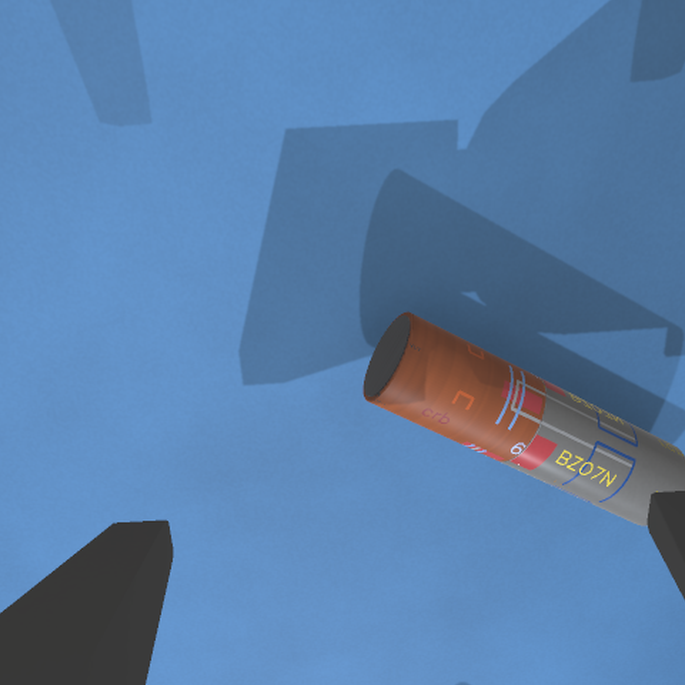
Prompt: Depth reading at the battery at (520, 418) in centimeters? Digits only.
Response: 12

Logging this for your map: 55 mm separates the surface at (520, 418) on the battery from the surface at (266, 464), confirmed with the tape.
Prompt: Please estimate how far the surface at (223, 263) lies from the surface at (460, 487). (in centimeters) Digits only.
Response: 7.2

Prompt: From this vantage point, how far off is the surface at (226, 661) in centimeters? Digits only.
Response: 16.6

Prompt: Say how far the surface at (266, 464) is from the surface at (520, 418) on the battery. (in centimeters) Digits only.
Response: 5.5

